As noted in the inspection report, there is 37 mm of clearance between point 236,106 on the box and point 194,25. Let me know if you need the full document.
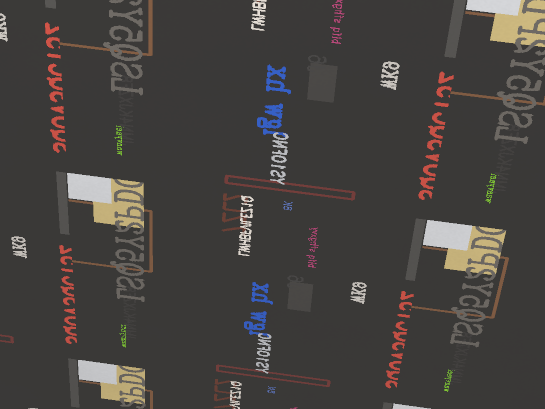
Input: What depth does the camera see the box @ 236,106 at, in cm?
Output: 61.8
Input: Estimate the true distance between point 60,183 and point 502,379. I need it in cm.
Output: 17.2
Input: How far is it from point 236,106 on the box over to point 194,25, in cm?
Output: 3.7
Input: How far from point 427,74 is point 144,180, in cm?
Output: 10.7
